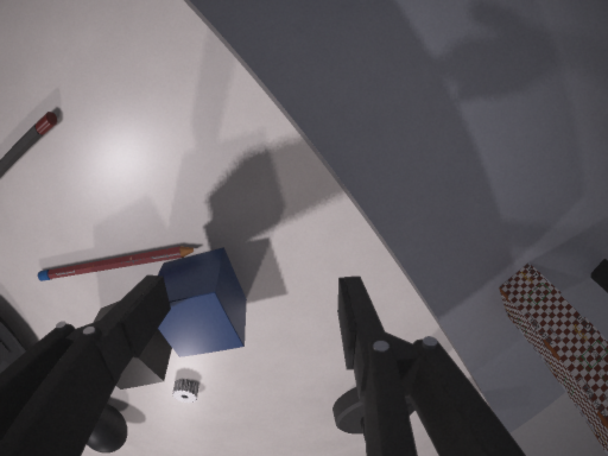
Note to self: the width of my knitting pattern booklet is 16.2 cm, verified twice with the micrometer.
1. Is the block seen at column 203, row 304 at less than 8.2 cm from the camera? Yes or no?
no
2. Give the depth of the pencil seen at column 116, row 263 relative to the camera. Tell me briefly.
15.9 cm, roughly.
